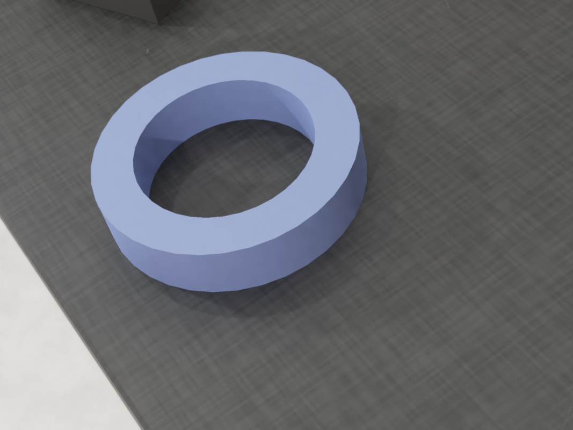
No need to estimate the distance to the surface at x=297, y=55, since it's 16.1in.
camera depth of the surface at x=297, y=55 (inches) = 16.1
